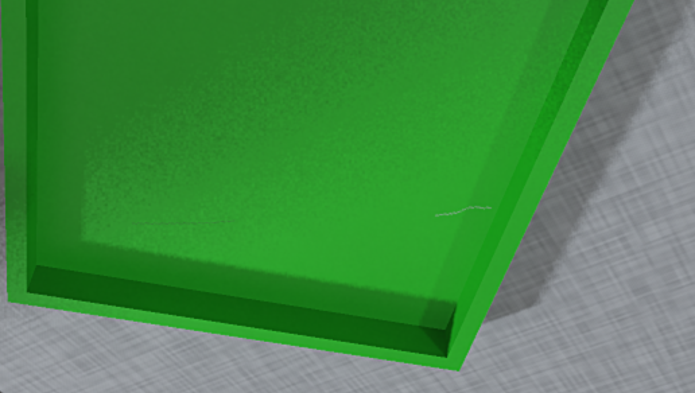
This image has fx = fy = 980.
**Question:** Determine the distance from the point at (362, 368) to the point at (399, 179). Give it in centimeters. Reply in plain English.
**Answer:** 6.4 centimeters

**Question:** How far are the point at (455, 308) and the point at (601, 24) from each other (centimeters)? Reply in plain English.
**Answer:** Close to 8 centimeters.

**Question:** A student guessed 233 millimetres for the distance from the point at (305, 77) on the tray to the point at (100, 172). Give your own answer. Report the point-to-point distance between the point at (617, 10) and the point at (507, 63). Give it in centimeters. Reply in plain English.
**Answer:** Just about 2.3 centimeters.

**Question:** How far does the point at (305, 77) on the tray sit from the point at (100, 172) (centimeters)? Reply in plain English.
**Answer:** They're about 4.7 centimeters apart.

